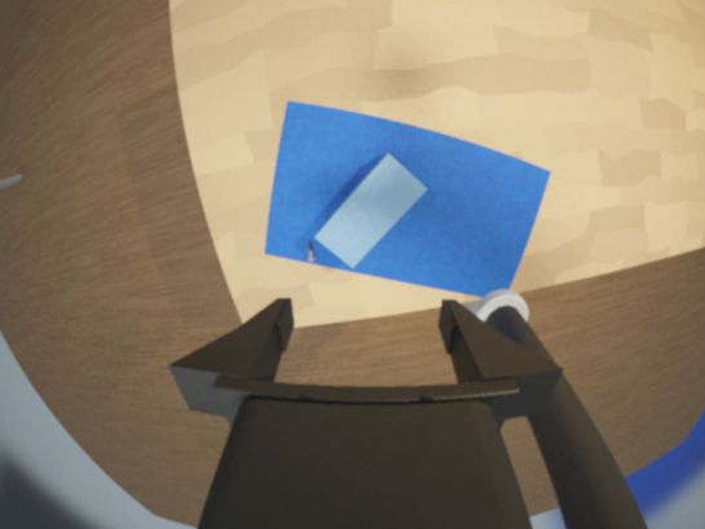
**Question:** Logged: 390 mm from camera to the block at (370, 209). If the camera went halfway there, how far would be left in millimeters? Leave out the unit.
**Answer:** 195

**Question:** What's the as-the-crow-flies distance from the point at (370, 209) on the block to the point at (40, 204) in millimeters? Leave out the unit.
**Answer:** 2684

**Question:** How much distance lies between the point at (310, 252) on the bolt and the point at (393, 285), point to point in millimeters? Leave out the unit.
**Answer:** 139

